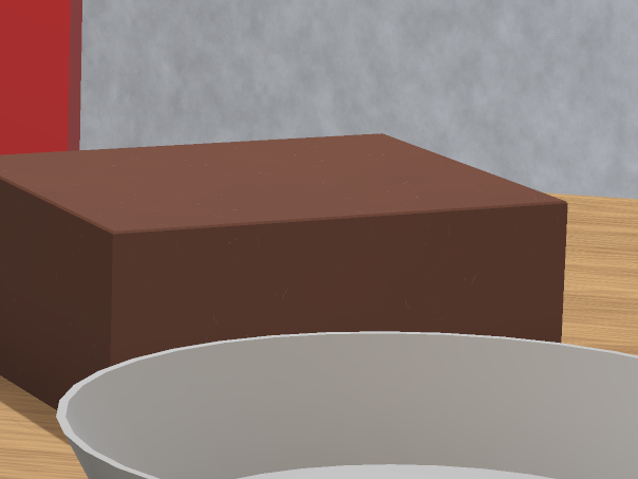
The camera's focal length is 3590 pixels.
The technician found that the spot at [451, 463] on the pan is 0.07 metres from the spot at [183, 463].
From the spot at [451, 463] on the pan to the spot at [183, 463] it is 0.07 metres.
